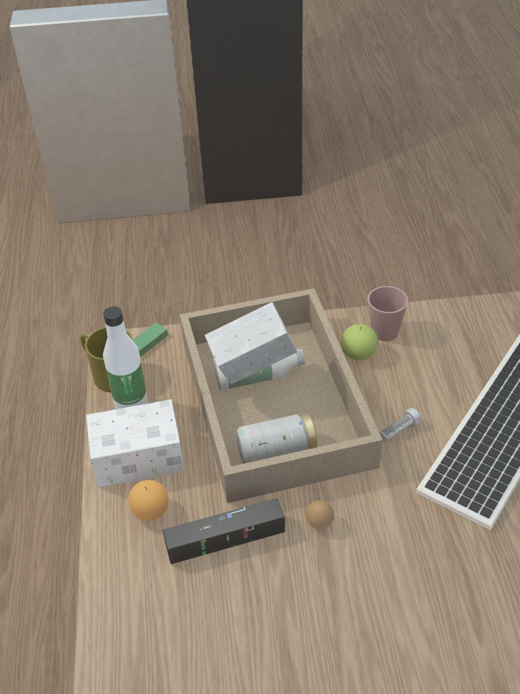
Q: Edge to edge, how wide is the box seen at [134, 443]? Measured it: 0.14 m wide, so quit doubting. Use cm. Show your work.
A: True size ≈ 14.0 cm, as given
No estimate is needed, so the answer is 14.0 cm.
